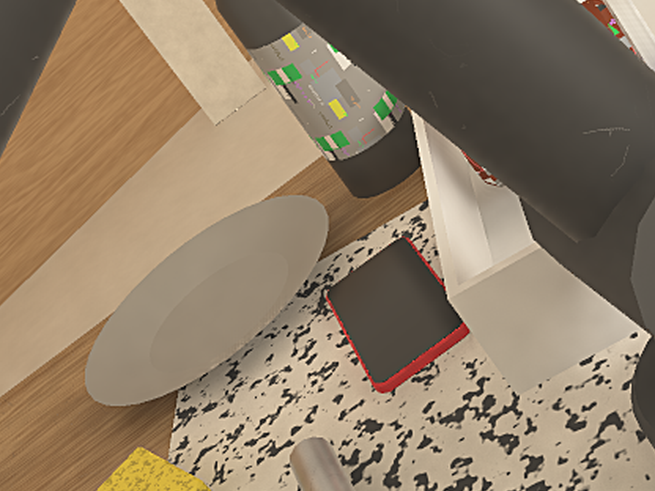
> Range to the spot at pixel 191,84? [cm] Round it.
about 392 centimetres
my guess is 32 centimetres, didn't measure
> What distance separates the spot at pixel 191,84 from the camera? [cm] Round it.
about 392 centimetres
